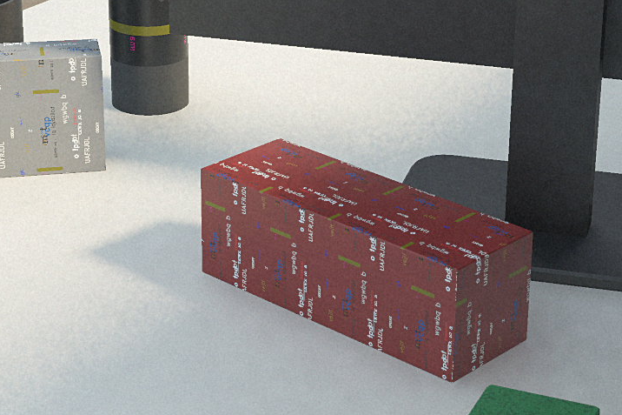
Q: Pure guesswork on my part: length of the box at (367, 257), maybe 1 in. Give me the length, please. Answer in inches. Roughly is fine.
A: 9 in
